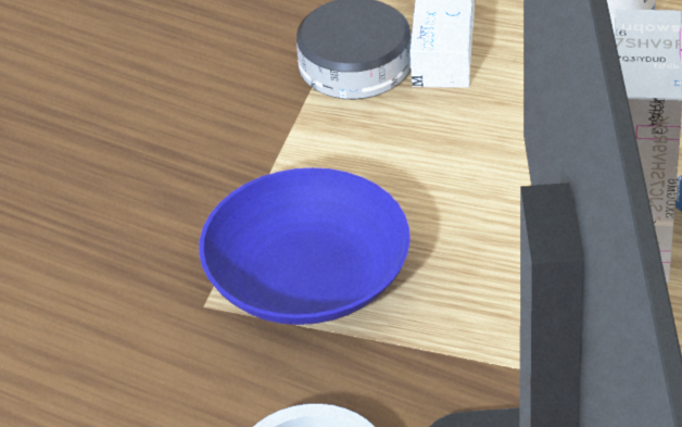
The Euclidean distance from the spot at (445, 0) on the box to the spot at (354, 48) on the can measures 8.6 cm.
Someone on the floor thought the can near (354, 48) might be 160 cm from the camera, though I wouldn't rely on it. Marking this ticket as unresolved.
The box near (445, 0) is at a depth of 151.9 cm.
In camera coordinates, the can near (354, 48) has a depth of 148.5 cm.
